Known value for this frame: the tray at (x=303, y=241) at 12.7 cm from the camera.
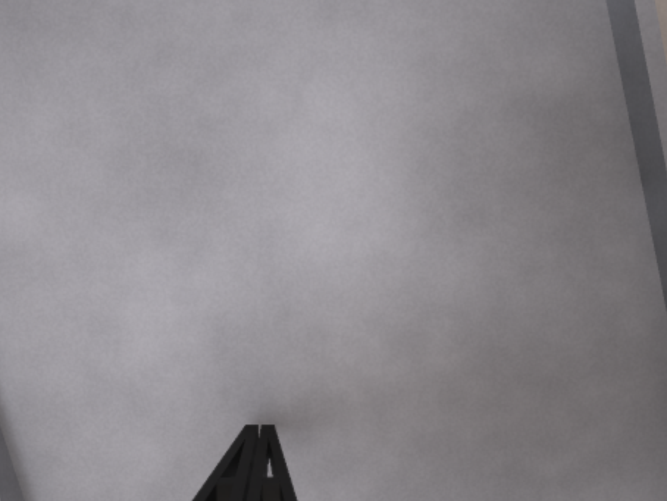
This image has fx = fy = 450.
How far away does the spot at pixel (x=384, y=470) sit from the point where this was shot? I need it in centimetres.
13.4
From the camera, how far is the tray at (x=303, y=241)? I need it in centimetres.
12.7
